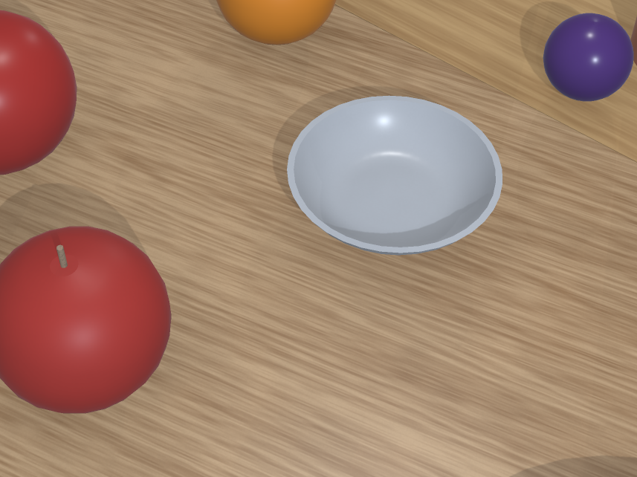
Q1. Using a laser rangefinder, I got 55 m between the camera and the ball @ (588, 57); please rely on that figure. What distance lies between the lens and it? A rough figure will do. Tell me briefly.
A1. It looks closer to 55 cm, so I'd double-check that 55 m.

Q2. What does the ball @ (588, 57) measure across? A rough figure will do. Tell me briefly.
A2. It measures about 4 cm.

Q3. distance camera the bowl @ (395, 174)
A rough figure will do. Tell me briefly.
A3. Looks like 54 cm.

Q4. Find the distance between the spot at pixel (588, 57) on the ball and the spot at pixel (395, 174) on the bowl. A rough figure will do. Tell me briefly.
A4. 11 cm or so.

